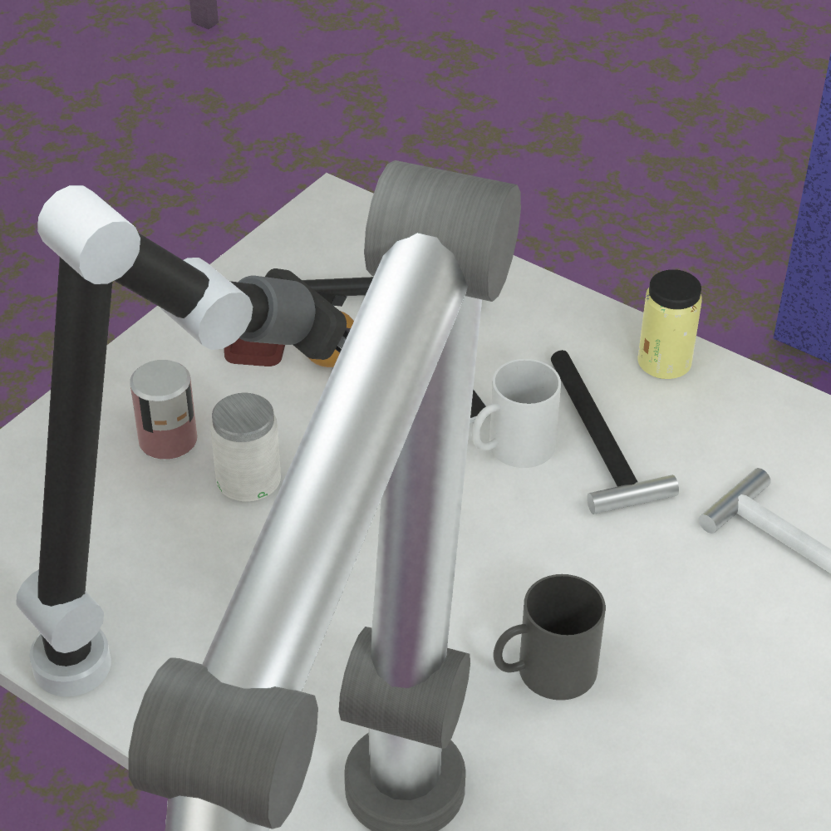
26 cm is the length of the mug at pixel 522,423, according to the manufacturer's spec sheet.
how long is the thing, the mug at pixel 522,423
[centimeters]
26
